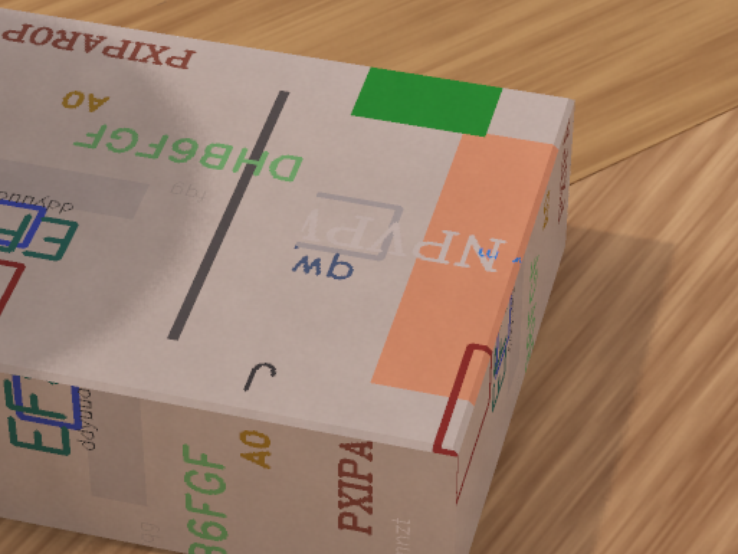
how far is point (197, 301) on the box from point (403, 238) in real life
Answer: about 3 centimetres
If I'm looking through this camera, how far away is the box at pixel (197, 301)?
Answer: about 37.4 centimetres
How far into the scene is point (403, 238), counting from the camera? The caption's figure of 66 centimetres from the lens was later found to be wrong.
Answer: about 38.4 centimetres
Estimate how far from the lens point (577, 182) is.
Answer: about 43.9 centimetres
